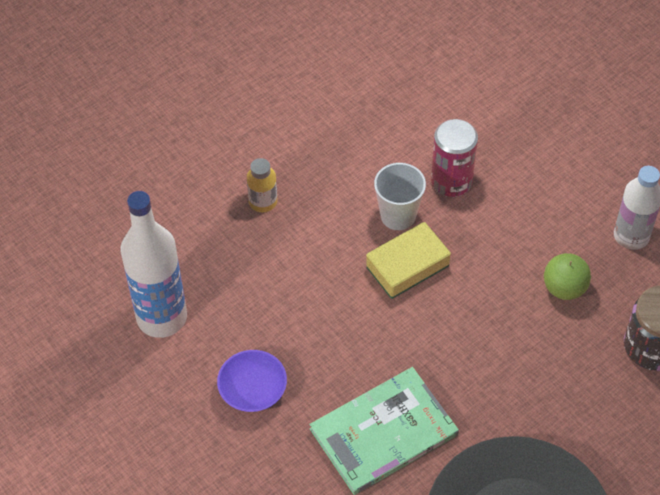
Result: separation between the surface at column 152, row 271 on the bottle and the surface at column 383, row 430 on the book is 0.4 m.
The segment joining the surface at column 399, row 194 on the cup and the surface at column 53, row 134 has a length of 0.6 m.
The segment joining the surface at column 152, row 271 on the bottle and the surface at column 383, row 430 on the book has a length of 0.4 m.
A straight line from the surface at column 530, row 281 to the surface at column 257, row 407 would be 0.5 m long.
